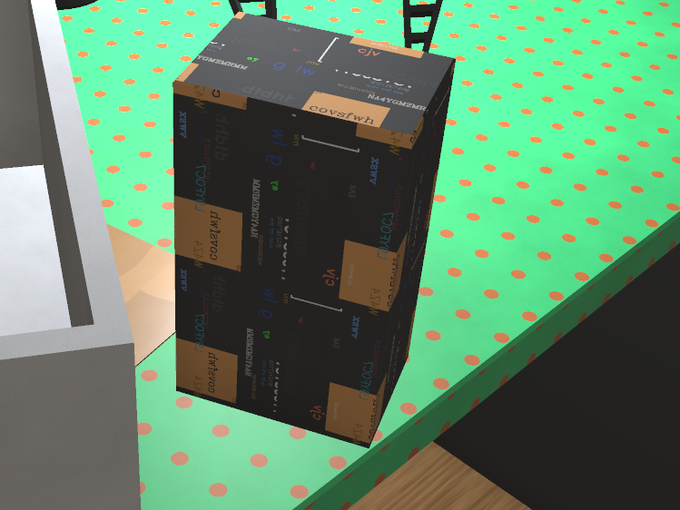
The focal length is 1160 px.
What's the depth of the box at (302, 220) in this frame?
The camera is separated from the box at (302, 220) by 44.3 centimetres.
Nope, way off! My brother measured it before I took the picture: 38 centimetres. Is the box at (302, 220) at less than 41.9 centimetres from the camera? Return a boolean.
True
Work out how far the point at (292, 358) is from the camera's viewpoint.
The z-distance from the camera to the point at (292, 358) is 41.7 centimetres.
